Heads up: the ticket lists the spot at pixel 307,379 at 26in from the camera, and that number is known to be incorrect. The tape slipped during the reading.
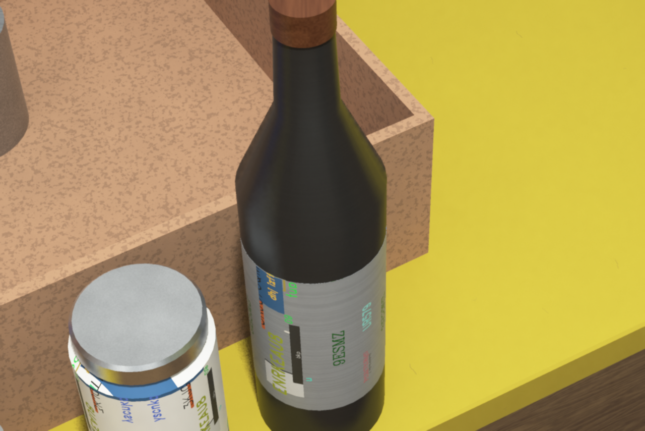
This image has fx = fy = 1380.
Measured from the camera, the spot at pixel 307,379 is 30in away.
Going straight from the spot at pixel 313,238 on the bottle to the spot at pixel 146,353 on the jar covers 4in.
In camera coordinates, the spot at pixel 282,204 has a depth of 26in.
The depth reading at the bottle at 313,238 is 26in.
